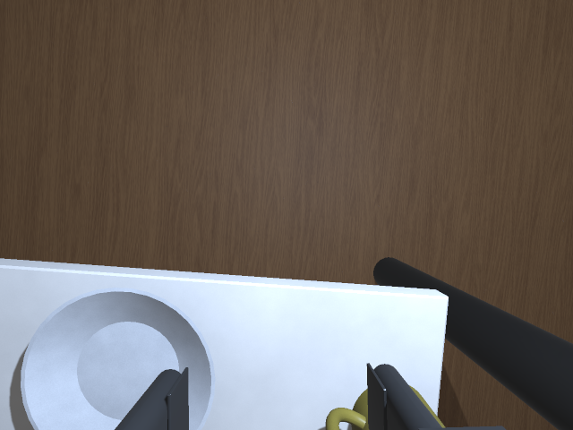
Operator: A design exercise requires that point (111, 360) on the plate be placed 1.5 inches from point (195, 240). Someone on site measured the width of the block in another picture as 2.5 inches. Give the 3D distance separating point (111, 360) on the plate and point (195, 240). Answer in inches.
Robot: It's about 28.7 inches.
